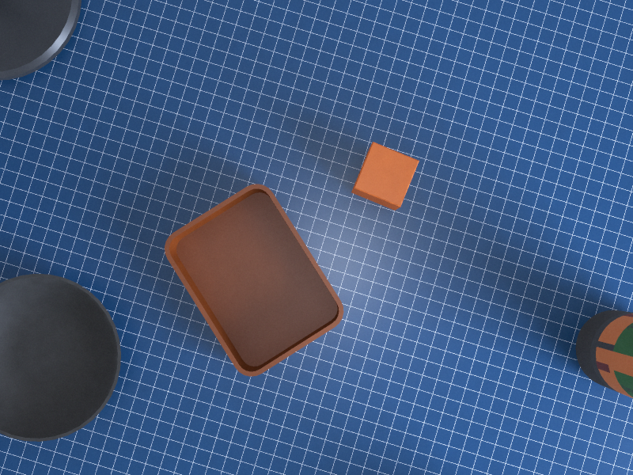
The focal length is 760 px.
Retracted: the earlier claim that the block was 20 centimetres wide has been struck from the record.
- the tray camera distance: 74.8 centimetres
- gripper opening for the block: 4.7 centimetres
